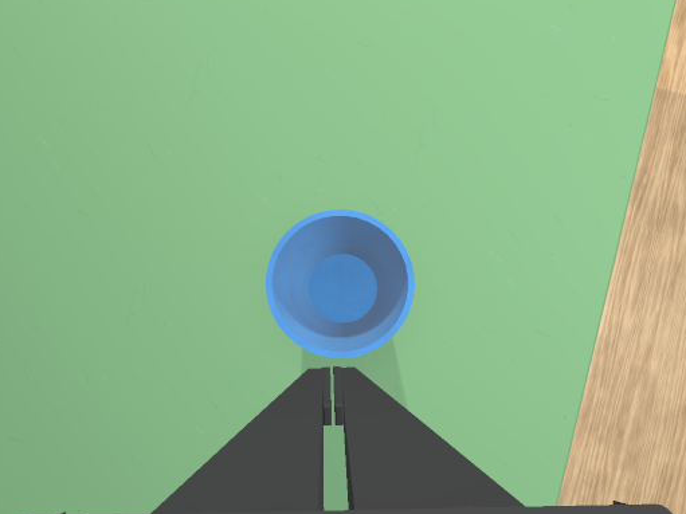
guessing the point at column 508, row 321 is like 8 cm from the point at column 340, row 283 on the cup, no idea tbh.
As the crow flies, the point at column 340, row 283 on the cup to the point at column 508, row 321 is 11 cm.
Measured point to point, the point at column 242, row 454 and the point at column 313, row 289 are 25 cm apart.
